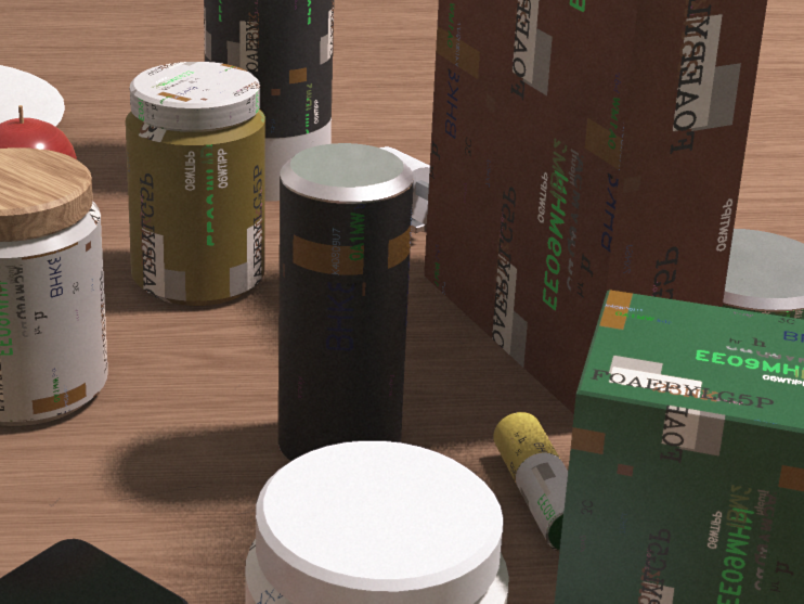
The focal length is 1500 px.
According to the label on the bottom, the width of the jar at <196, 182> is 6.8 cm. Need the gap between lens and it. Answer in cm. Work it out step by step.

Real size = 6.8 cm (as stated)
Edges: (128, 183), (264, 183)
Size in pixels = 264 - 128 = 136 px
Distance = focal length * real size / size in pixels = 1500 * 6.8 / 136 = 75.0 cm
